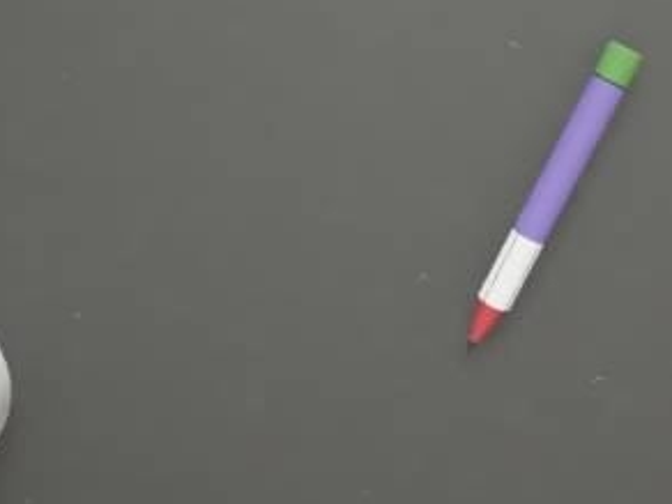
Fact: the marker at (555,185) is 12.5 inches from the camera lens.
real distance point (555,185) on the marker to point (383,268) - 3 inches
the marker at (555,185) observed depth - 12.5 inches
